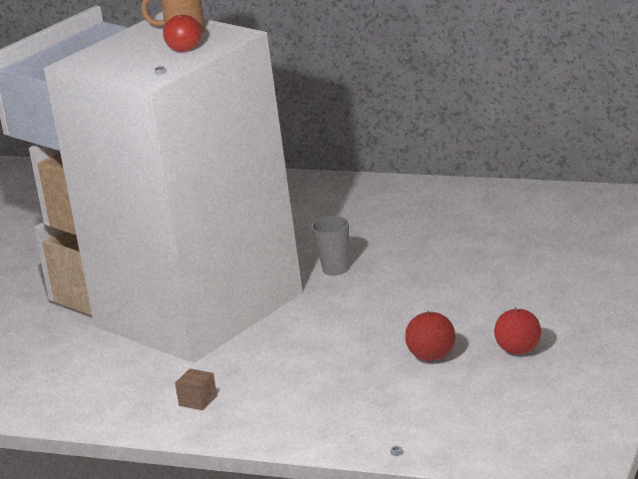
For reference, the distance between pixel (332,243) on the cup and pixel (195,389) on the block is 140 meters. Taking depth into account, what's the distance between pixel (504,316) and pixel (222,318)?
Around 0.49 meters, point to point.

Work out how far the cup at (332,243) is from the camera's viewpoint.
Somewhere near 3.47 meters.

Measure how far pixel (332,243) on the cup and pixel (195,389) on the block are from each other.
Roughly 0.47 meters. The 140 meters figure must have the wrong number or unit.

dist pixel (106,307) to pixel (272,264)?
approx 0.3 meters

